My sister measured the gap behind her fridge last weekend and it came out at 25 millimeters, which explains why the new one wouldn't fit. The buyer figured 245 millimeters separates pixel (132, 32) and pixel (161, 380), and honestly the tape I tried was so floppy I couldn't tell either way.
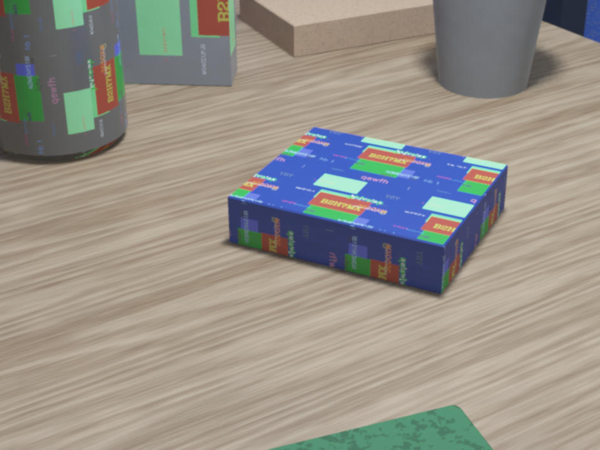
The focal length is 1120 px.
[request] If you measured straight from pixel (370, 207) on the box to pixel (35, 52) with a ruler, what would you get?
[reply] 206 millimeters
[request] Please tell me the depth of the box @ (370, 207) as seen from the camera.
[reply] 527 millimeters
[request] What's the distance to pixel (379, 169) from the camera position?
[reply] 563 millimeters
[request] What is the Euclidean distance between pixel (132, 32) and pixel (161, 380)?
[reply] 332 millimeters
